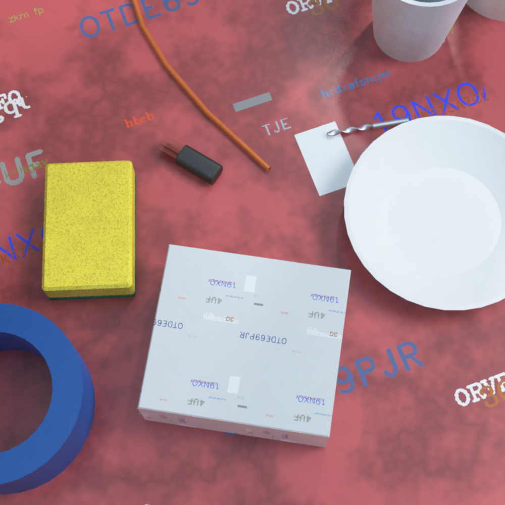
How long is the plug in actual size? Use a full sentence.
The overall length of the plug works out to 4.8 cm.
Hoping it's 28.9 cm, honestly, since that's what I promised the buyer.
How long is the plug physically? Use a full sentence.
Along its longest axis, the plug measures 4.8 cm.
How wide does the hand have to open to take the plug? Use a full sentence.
The true width of the plug is 1.6 cm.
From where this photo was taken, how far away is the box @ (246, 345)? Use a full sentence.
The z-distance from the camera to the box @ (246, 345) is 63.8 cm.
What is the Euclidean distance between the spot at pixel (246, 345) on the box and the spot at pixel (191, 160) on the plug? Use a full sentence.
The spot at pixel (246, 345) on the box and the spot at pixel (191, 160) on the plug are 14.9 cm apart.
